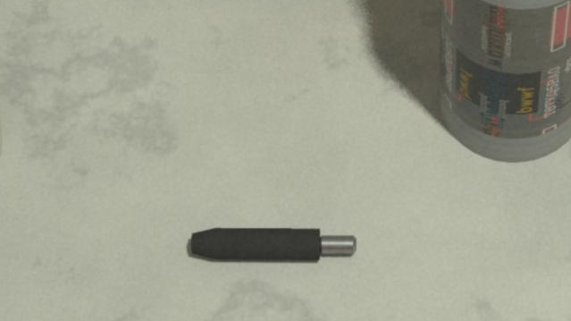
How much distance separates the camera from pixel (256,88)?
about 0.602 meters
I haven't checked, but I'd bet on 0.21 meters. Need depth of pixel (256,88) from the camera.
about 0.602 meters
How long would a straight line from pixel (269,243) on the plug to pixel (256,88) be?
about 0.061 meters
